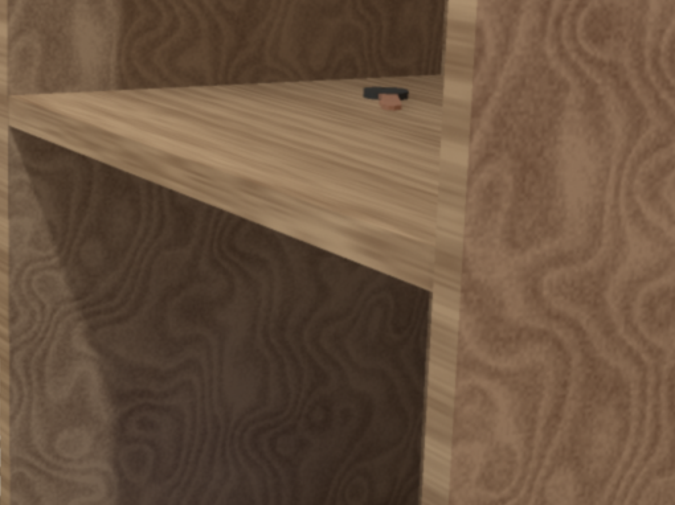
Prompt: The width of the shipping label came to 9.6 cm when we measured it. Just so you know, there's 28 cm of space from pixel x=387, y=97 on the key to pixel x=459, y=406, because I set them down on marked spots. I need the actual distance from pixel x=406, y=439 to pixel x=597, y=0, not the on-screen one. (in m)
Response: ~0.427 meters

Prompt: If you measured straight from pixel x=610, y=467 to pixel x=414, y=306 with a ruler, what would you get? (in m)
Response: ~0.349 meters

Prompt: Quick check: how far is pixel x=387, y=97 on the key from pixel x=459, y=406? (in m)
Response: 0.28 meters

